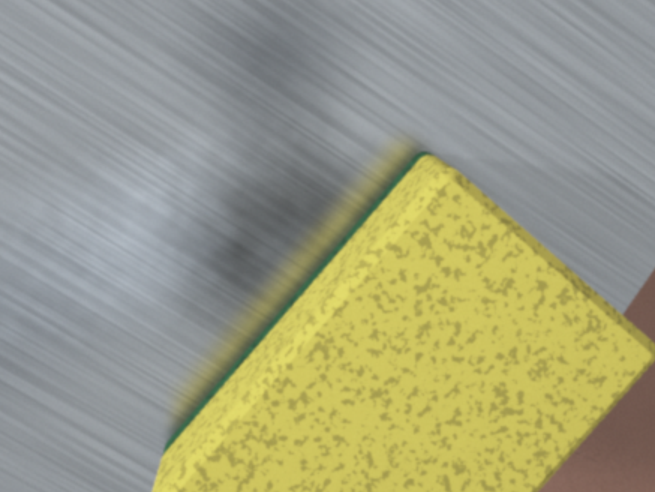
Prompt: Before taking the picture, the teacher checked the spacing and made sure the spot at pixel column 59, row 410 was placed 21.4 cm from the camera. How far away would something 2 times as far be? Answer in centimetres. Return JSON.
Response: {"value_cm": 42.8}

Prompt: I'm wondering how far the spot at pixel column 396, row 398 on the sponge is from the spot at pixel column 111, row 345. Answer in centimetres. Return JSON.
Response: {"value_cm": 6.7}

